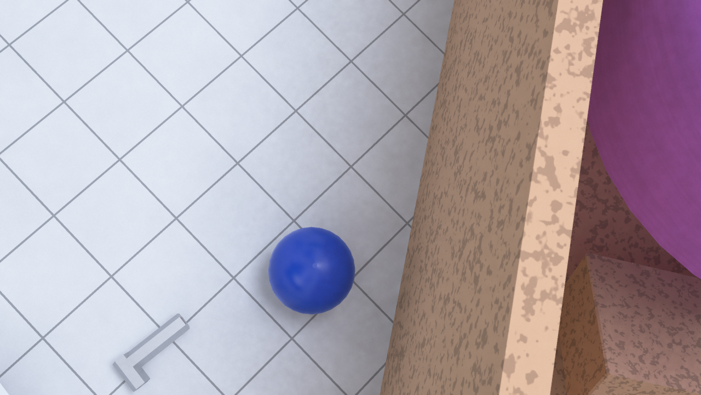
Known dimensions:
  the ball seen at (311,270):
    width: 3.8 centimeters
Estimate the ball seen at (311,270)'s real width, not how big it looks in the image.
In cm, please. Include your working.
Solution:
Physical size = 3.8 cm (your figure)
So the width is 3.8 cm.
